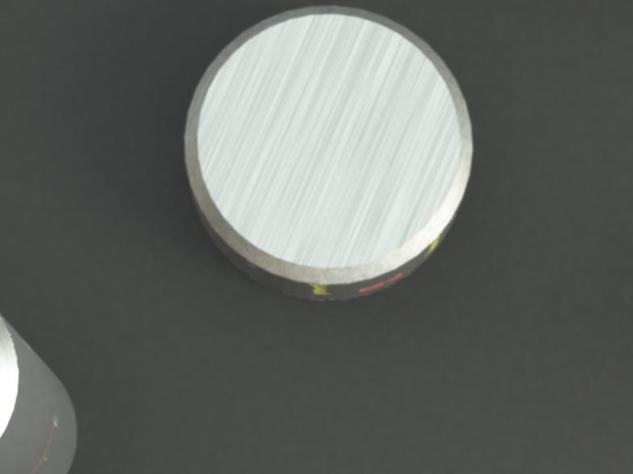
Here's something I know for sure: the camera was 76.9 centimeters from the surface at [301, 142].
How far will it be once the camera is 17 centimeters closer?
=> 59.9 centimeters
